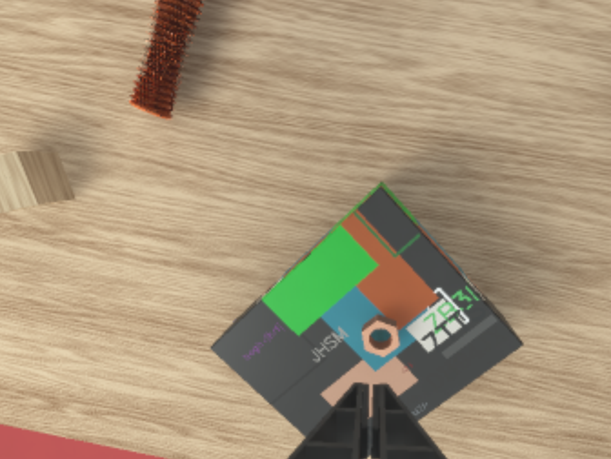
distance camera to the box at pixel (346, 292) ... 188 mm.
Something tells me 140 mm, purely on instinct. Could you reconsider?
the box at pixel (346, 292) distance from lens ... 188 mm.
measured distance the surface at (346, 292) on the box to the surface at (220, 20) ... 145 mm.
